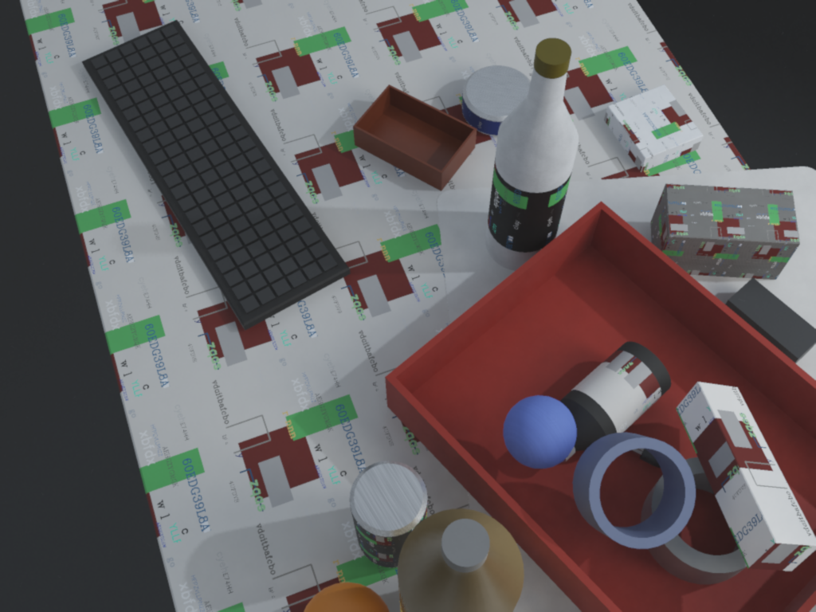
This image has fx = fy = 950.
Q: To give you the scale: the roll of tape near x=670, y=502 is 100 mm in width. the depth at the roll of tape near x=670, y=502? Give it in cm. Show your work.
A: Physical size = 10.0 cm (your figure)
Opposite edges: (574, 470), (692, 509)
Apparent size = sqrt((692 - 574)^2 + (509 - 470)^2) = 124 px
Depth = focal length * physical size / apparent size = 950 * 10.0 / 124 = 76.6 cm
